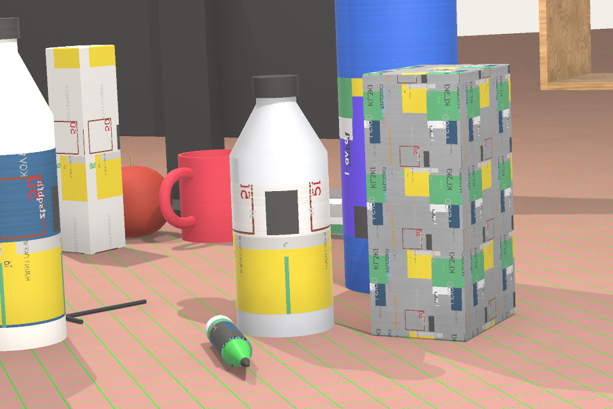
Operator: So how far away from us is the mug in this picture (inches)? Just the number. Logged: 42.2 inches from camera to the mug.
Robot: 42.2
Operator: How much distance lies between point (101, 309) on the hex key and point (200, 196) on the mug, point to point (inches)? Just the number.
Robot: 8.9
